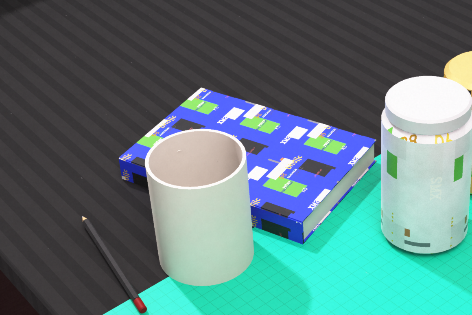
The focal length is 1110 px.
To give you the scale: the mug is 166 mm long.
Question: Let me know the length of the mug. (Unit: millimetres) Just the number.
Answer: 166

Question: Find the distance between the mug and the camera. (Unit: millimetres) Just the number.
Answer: 1121

